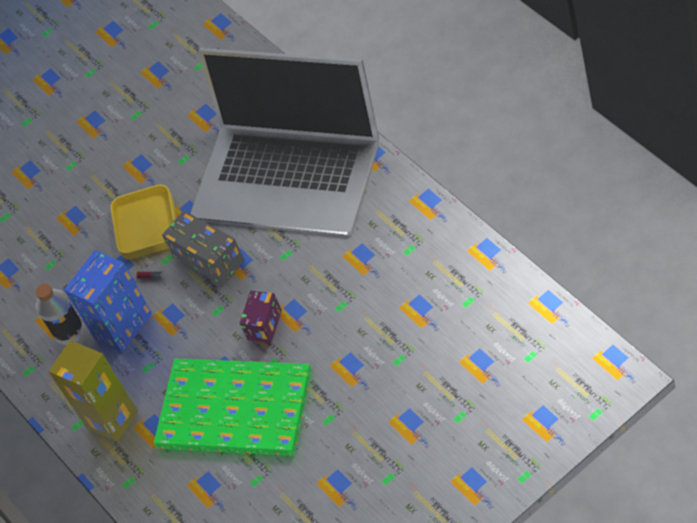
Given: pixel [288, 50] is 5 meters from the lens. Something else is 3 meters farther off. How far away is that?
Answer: 8 meters
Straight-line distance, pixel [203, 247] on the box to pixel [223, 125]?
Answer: 0.3 meters
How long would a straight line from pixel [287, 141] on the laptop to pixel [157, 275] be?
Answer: 0.4 meters
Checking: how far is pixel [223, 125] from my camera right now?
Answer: 3.9 meters
